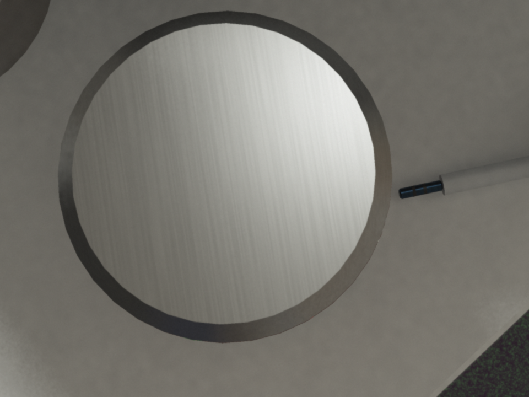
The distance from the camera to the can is 228mm.
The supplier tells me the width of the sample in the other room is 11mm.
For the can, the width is 73mm.
